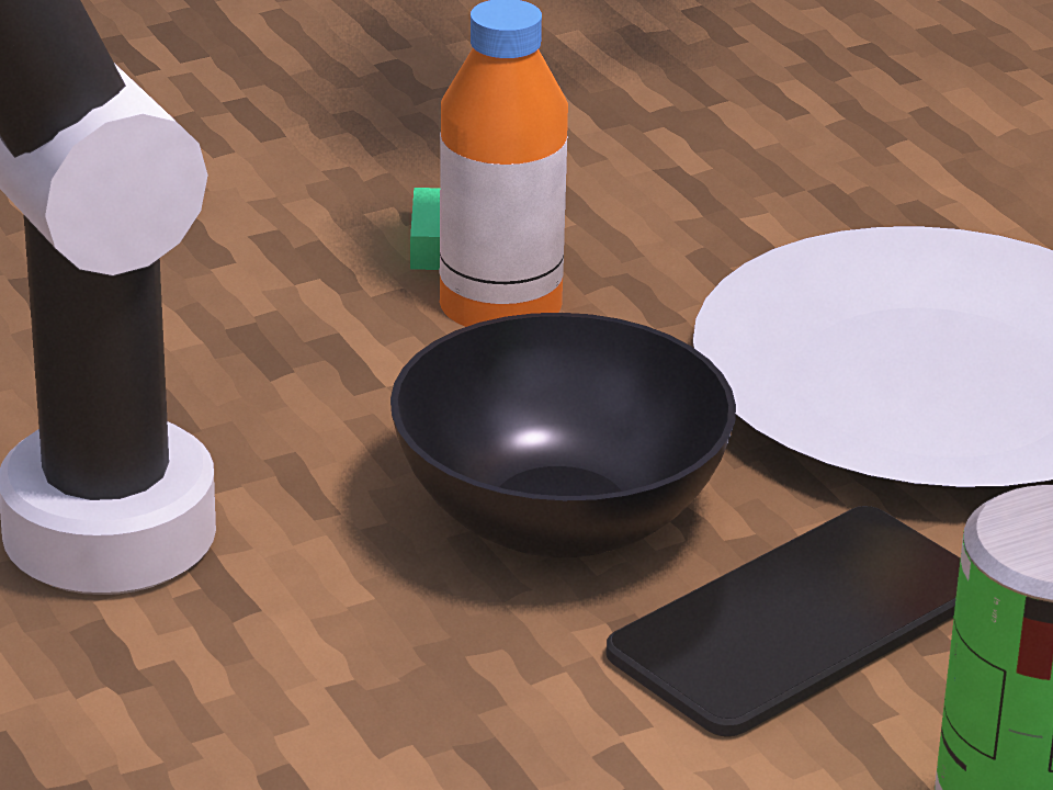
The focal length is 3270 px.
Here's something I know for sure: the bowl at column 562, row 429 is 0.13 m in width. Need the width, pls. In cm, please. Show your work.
Real span ≈ 13.0 cm (from the question)
Answer: 13.0 cm
